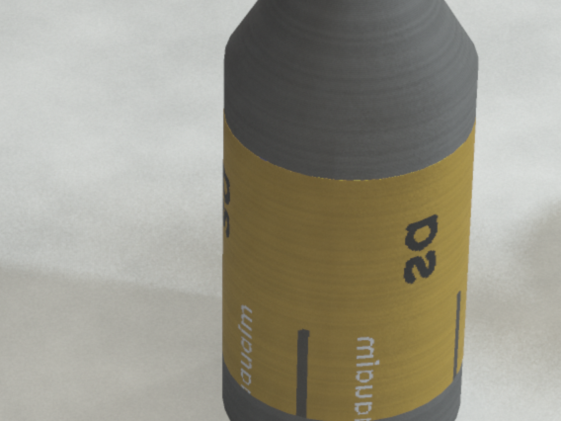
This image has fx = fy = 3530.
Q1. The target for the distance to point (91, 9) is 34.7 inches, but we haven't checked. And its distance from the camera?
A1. It's 40.6 inches away.

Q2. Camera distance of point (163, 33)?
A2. Point (163, 33) sits about 40.3 inches away.

